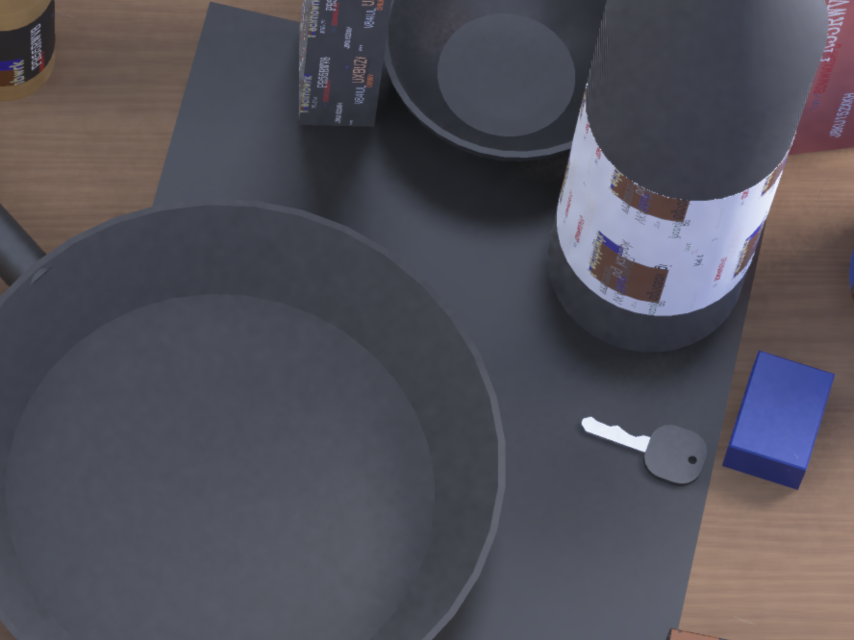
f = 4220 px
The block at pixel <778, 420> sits 6 ft from the camera.
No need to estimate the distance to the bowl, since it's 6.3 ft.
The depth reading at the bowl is 6.3 ft.
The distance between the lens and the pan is 6.1 ft.
